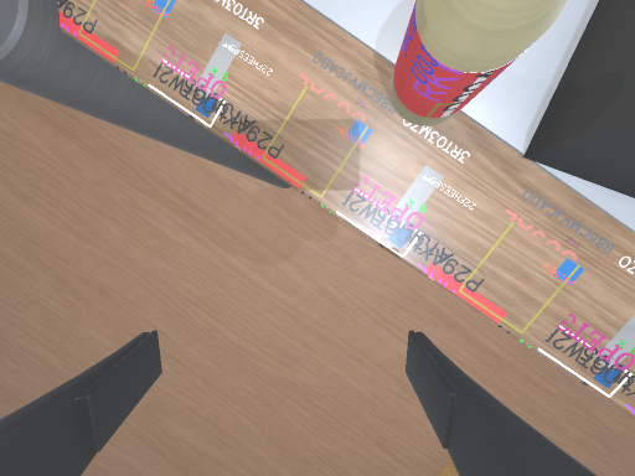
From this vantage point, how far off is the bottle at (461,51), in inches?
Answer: About 3.9 inches from the camera.
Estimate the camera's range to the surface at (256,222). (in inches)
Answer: It's roughly 45.2 inches from the lens.
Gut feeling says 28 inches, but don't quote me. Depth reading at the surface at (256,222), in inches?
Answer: It's roughly 45.2 inches from the lens.
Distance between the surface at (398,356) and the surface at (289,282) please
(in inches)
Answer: Just about 21.7 inches.
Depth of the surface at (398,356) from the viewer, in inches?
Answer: It's 44.7 inches away.
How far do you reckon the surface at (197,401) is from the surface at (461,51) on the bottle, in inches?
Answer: About 60.7 inches, straight-line.
